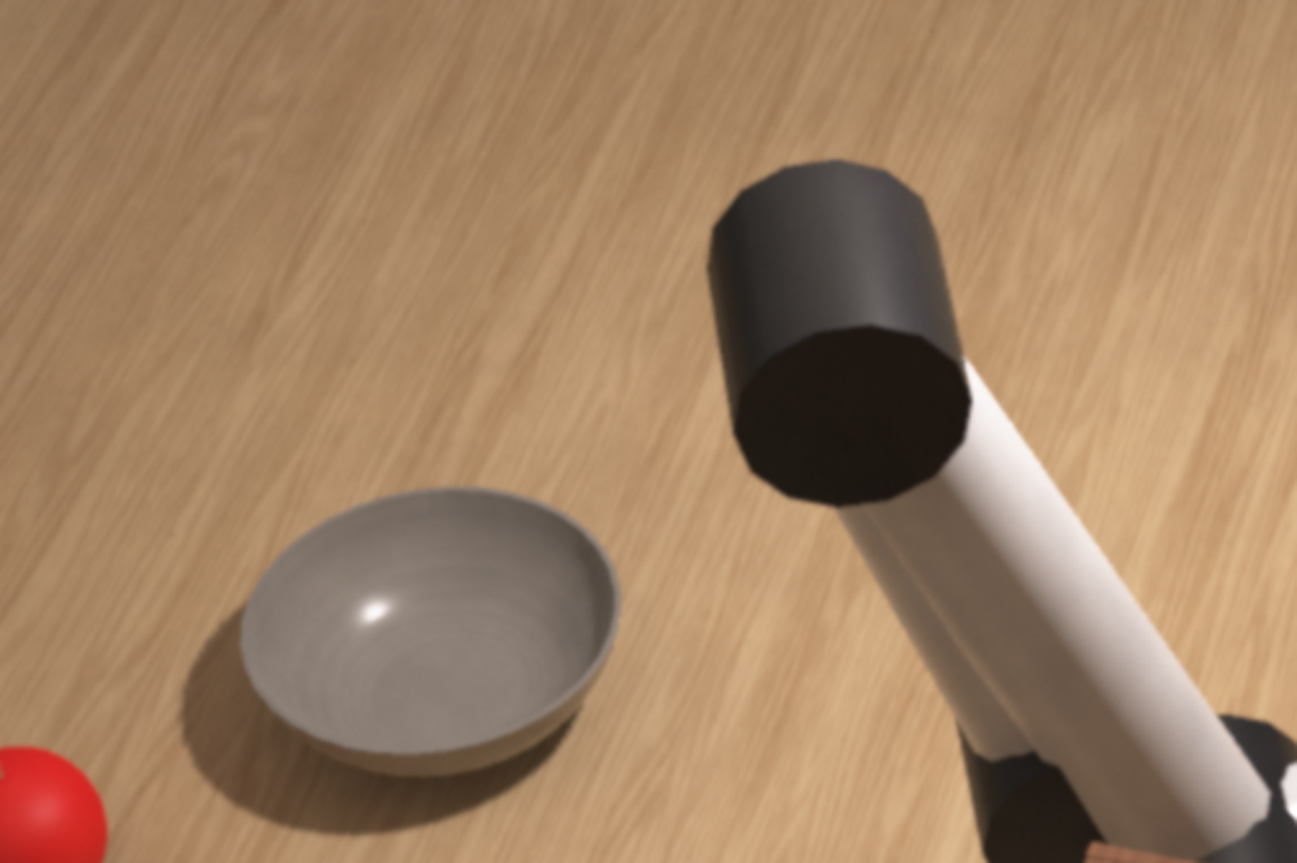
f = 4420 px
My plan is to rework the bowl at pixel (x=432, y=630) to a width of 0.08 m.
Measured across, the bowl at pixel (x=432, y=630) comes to 0.17 m.
